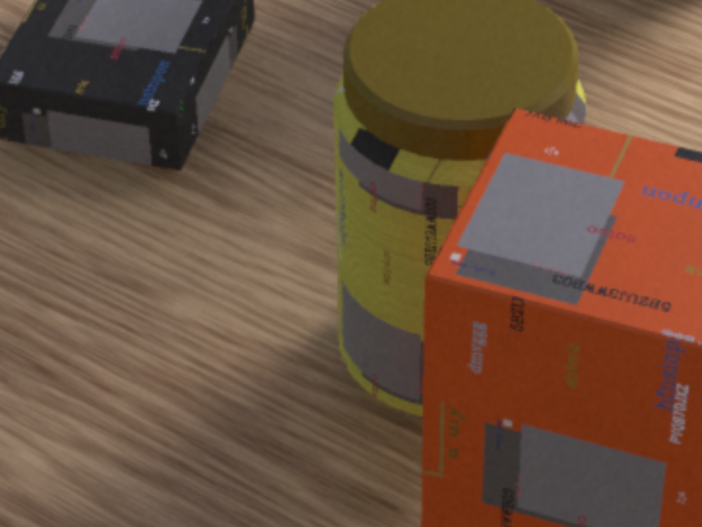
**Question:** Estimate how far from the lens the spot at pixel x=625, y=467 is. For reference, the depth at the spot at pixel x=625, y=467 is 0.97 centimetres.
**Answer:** That 0.97 centimetres doesn't fit this picture. I'd estimate 57.3 centimetres.

